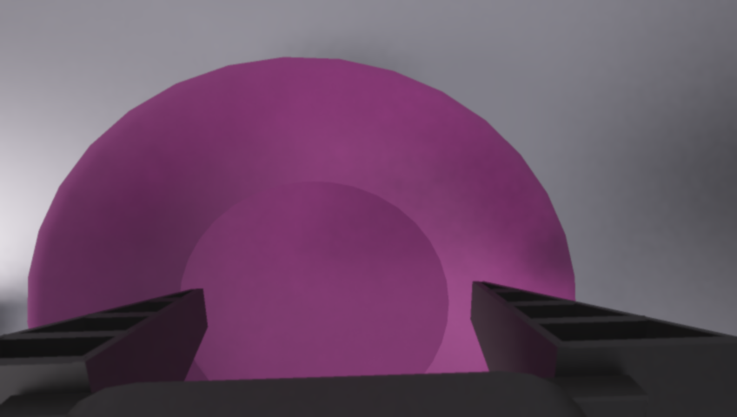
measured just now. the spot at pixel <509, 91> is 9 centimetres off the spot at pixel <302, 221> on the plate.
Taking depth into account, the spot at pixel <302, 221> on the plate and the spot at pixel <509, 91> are 9 centimetres apart.
